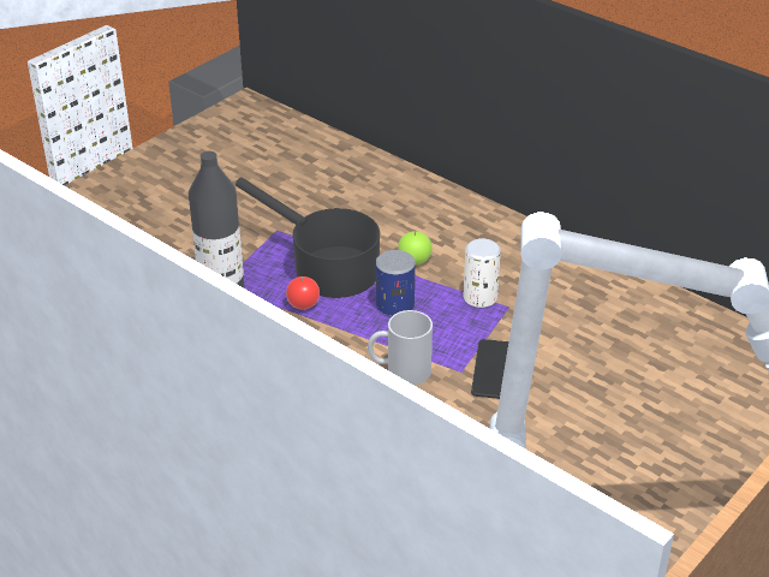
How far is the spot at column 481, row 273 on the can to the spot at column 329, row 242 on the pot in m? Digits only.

0.36

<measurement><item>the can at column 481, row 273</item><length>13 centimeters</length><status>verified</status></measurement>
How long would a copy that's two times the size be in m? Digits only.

0.26

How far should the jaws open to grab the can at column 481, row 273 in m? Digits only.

0.06

